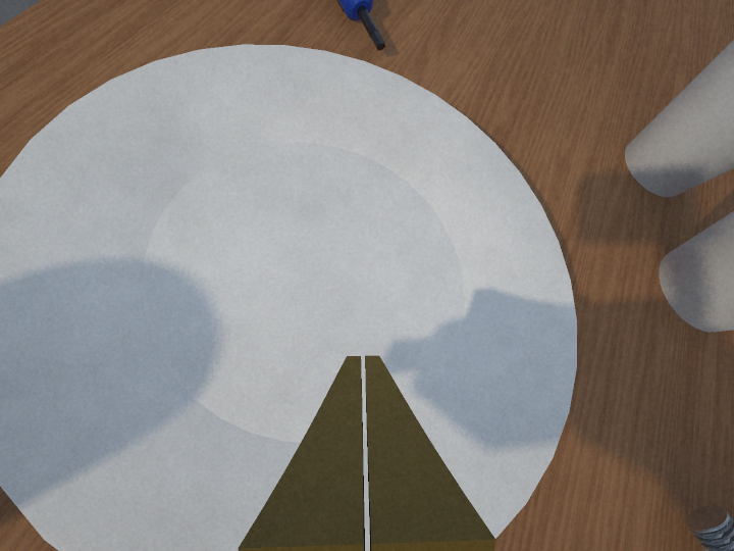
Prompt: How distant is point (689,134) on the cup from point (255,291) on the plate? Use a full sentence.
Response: The distance from point (255,291) on the plate to point (689,134) on the cup is 252 millimeters.

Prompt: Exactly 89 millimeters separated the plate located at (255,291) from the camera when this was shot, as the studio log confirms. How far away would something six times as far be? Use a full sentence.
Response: It works out to 534 millimeters.

